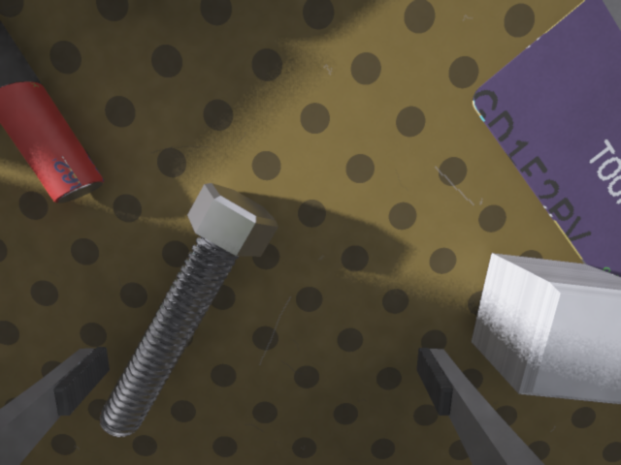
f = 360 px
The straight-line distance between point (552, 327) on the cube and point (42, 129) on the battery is 105mm.
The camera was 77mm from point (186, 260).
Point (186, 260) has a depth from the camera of 77mm.
